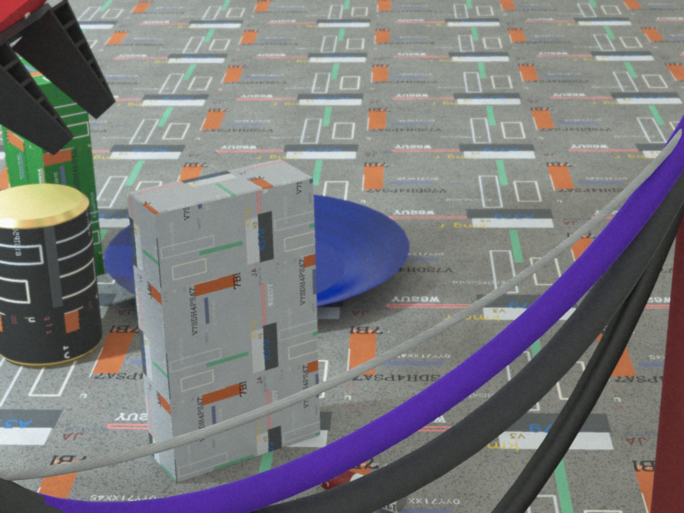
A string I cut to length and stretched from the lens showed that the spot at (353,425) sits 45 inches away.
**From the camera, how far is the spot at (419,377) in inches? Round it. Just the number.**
48

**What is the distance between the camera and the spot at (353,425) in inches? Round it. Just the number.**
45

